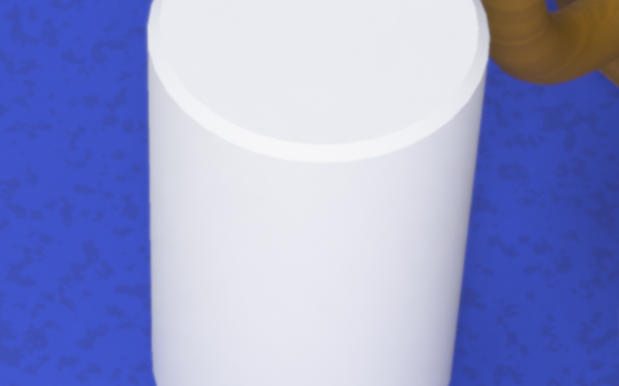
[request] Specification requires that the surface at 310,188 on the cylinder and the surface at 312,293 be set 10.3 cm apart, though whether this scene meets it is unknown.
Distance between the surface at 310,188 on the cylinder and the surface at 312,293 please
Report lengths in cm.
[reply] 2 centimetres
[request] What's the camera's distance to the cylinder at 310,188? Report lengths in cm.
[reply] 34.5 centimetres
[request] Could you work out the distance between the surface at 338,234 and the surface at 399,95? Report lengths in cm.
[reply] 1.9 centimetres
